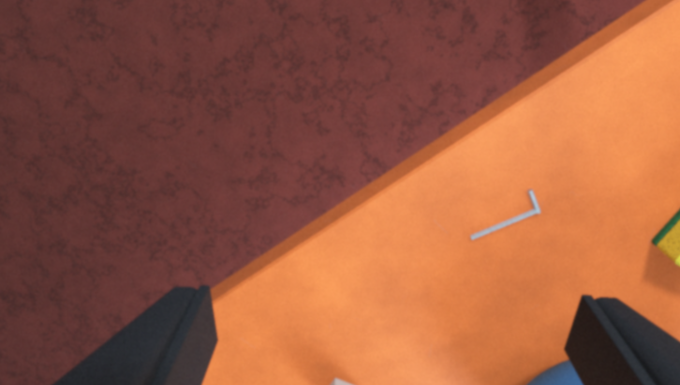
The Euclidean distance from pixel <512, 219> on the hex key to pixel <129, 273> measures 1346 mm.
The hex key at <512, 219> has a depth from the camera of 321 mm.
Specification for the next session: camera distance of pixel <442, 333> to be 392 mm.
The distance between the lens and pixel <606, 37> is 279 mm.
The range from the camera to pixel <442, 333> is 374 mm.
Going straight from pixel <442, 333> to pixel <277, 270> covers 151 mm.
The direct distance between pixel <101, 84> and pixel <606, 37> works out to 1176 mm.
